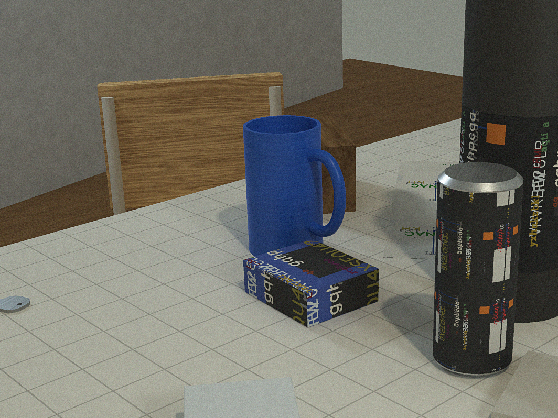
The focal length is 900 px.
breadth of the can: 0.05 m.
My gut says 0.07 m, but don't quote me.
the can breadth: 0.05 m.
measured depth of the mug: 0.76 m.
